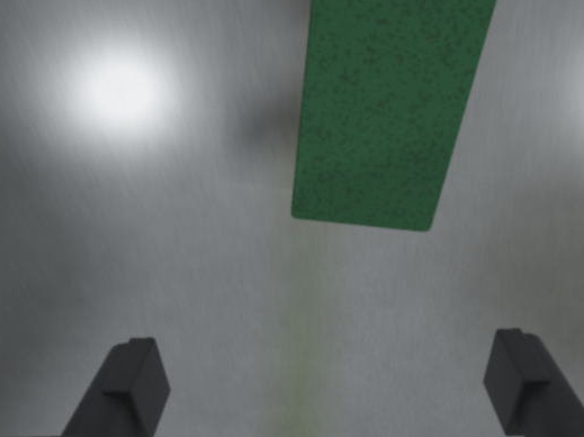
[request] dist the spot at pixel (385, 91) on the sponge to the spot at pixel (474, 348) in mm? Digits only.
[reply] 202
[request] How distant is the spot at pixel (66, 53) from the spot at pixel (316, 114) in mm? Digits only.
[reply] 123
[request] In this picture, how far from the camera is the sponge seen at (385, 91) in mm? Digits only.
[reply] 170
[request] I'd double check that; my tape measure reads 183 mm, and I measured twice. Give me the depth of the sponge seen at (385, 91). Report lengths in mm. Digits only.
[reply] 183
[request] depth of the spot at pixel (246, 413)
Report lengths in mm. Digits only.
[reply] 346
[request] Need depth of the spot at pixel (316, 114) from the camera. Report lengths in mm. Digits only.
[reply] 190
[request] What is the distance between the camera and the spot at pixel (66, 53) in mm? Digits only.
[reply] 222
